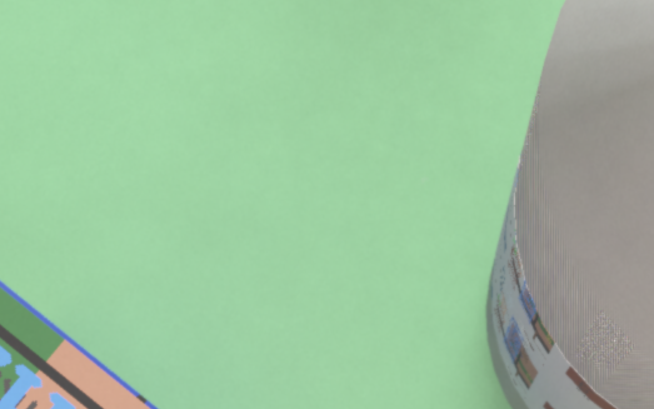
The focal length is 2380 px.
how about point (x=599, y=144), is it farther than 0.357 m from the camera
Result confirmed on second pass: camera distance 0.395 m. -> Yes.
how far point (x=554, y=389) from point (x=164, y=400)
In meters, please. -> 0.166 m
